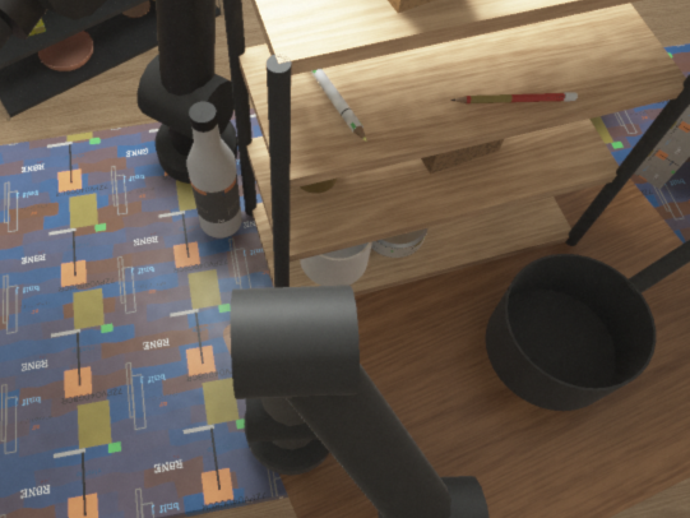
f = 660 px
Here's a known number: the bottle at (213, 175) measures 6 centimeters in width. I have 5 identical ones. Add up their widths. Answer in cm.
30 cm

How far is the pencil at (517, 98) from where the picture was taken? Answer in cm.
67.3 cm

